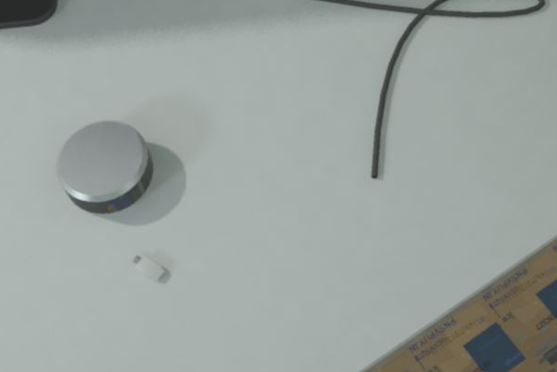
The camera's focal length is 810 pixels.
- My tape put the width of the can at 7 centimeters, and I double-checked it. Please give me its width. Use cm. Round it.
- I'll go with the given 7 centimeters.
